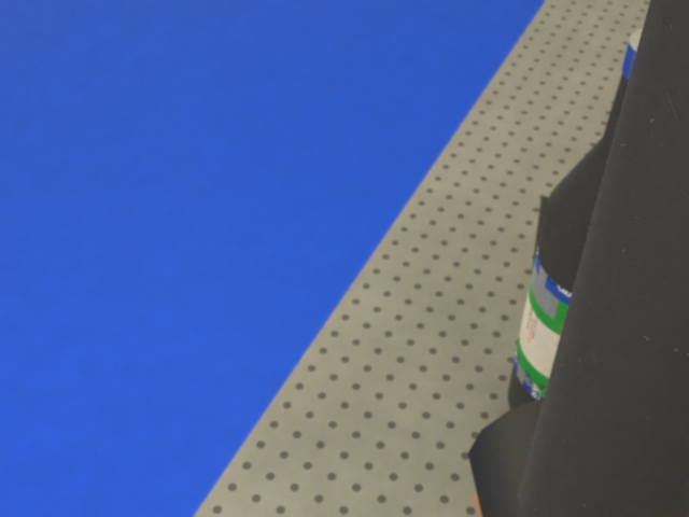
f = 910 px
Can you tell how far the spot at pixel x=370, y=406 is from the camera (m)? 0.665 meters
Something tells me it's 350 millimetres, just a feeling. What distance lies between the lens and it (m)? 0.665 meters
